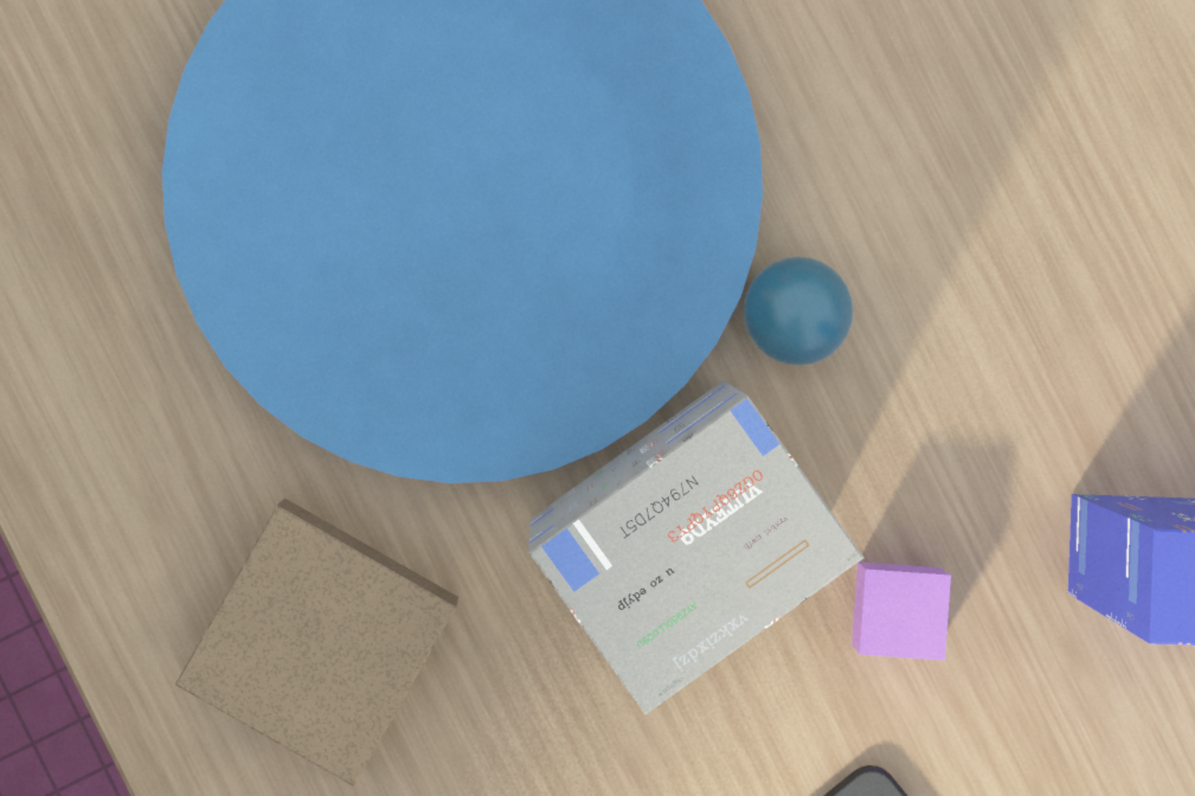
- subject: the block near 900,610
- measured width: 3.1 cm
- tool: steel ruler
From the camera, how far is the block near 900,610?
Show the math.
True span ≈ 3.1 cm (given)
Opposite edges: (854, 607), (947, 614)
Span in pixels = √((947 − 854)² + (614 − 607)²) = 93 px
Focal length ≈ 3370 px
Distance from the camera = focal length × true span / span in pixels = 3370 × 3.1 / 93 = 112.3 cm
